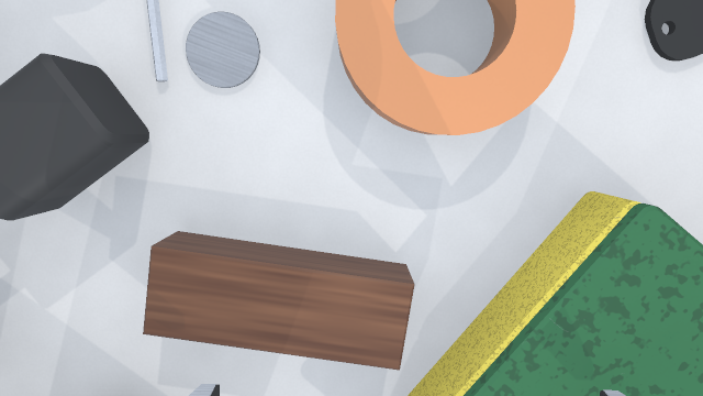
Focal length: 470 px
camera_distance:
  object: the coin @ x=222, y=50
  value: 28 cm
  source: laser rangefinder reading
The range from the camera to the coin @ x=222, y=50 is 28 cm.
